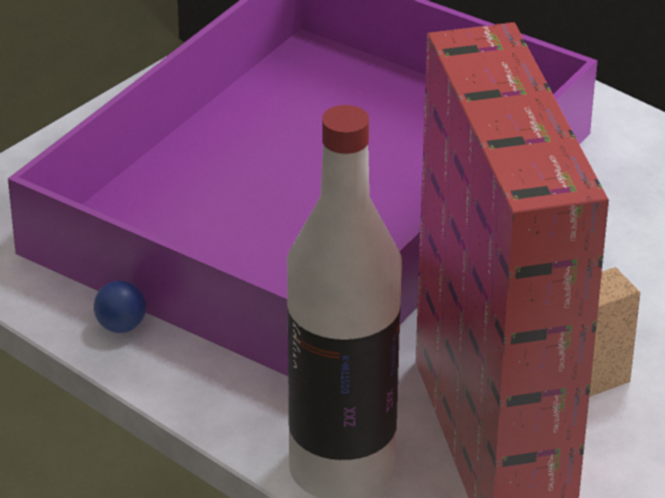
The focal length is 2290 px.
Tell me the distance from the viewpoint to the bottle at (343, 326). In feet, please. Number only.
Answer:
4.9
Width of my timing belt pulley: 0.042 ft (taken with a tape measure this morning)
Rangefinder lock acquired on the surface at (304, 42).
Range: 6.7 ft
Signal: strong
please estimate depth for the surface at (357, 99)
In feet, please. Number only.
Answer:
6.5
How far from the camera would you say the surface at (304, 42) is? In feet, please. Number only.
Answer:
6.7
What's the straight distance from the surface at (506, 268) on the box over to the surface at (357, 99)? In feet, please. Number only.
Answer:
1.9
